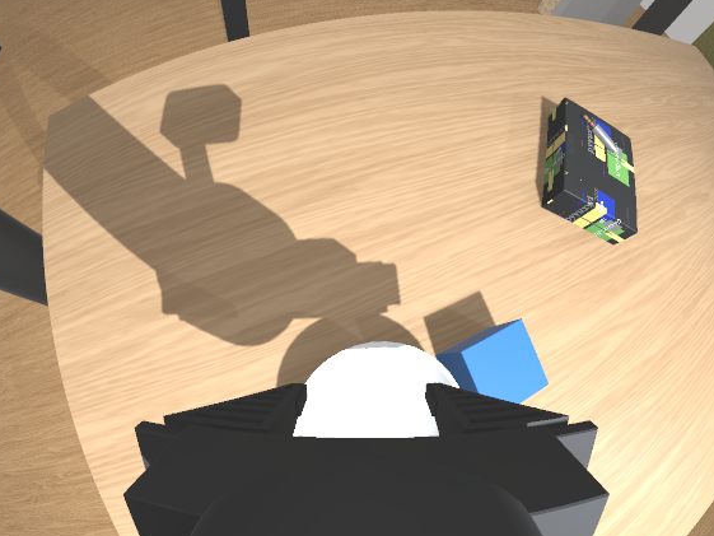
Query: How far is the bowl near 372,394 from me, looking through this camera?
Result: ~8.3 in.
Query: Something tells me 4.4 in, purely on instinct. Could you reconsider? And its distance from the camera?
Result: ~8.3 in.
